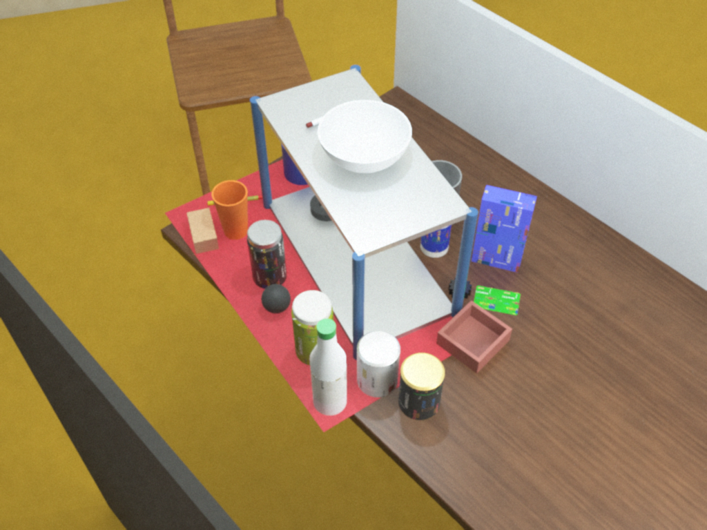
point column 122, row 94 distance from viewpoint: 3.4 metres
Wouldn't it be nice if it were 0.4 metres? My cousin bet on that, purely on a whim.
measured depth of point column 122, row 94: 3.4 metres
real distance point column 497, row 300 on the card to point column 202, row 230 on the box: 0.6 metres
